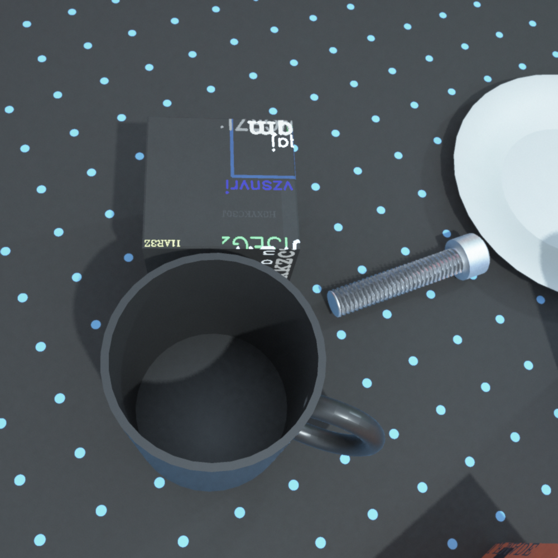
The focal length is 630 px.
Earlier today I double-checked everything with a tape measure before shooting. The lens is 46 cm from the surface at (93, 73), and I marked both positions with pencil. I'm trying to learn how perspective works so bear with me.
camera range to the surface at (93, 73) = 46 cm.
